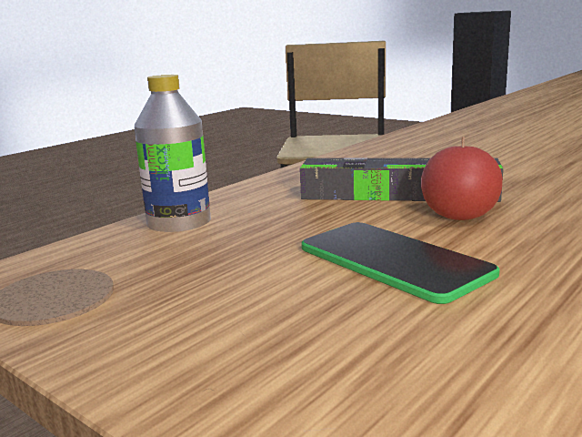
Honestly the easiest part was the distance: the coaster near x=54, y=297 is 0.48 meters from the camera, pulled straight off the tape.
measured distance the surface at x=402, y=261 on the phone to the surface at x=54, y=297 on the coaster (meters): 0.28
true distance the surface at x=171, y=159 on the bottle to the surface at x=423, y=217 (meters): 0.26
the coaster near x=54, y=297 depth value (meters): 0.48
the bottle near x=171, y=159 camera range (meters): 0.6
